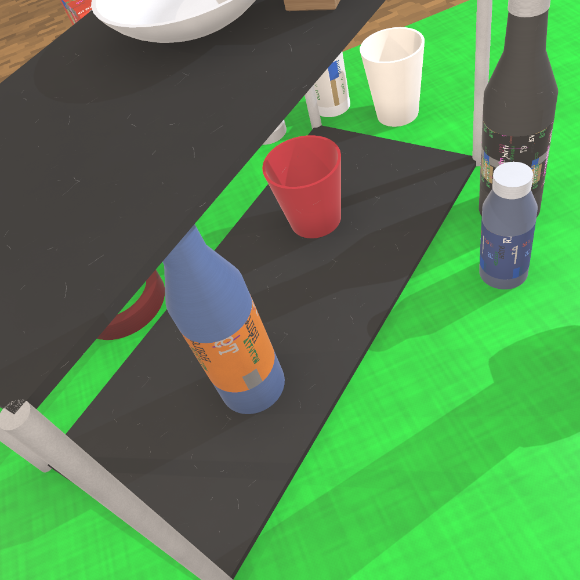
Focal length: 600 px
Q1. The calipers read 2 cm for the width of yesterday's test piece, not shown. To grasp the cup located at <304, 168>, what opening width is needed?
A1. 7.1 cm

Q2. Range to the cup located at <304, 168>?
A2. 64.5 cm

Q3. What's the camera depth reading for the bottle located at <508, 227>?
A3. 49.9 cm

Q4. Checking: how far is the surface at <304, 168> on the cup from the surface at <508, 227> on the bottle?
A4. 23.4 cm

